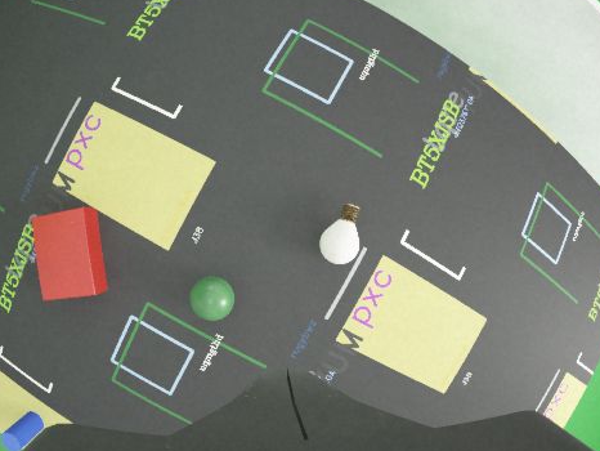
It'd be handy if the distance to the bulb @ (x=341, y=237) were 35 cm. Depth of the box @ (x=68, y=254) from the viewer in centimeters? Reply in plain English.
31.1 centimeters or so.
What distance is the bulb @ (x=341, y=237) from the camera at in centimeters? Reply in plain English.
Approximately 33.6 centimeters.
